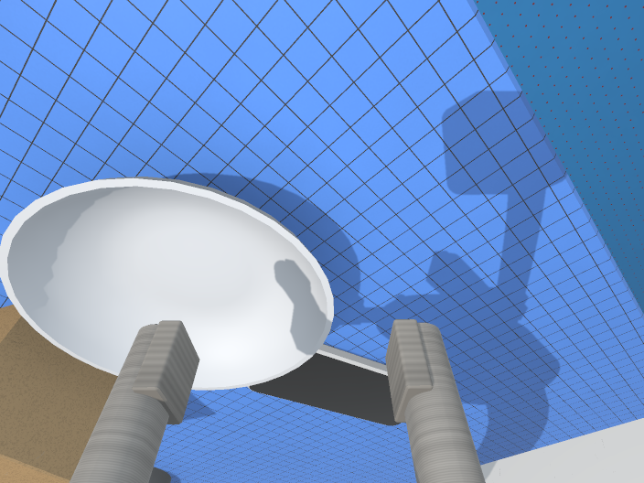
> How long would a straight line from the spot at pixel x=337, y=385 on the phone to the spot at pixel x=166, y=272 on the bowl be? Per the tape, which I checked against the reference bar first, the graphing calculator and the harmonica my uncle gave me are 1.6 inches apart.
5.7 inches
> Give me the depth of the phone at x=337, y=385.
9.8 inches
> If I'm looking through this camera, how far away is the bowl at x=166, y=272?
7 inches
